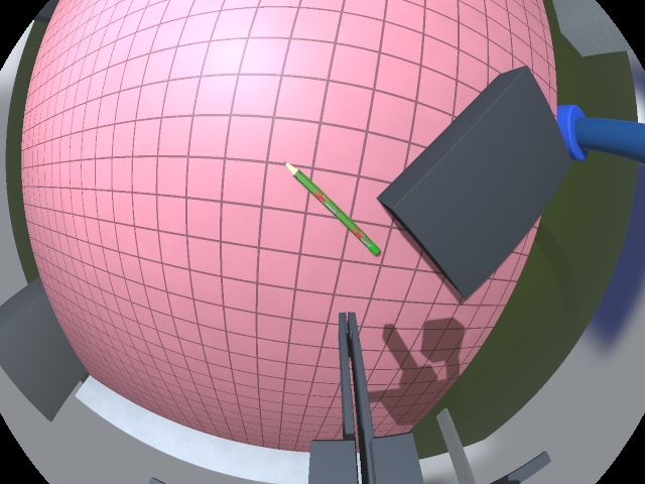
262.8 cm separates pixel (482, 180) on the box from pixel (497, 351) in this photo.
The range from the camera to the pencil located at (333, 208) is 24.9 cm.
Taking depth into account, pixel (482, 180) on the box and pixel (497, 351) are 262.8 cm apart.
